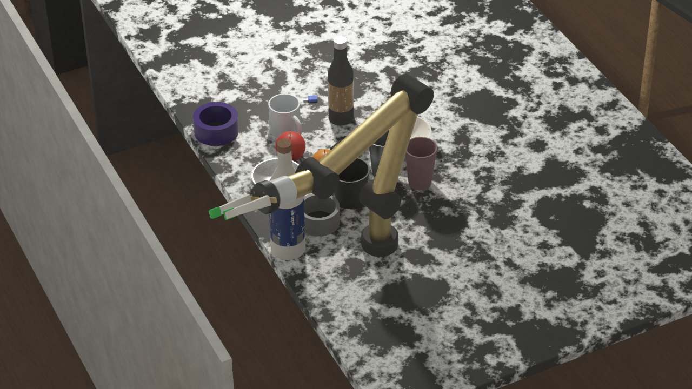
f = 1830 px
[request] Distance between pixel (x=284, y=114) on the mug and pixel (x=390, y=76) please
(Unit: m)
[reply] I get 0.35 metres.
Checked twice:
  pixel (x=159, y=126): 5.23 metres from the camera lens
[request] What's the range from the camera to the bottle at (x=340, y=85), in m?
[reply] 4.27 metres from the camera.
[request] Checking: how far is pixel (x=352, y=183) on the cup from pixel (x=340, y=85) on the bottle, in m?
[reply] I get 0.31 metres.
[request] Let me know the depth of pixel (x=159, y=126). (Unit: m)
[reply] 5.23 metres, going by the figure you gave.
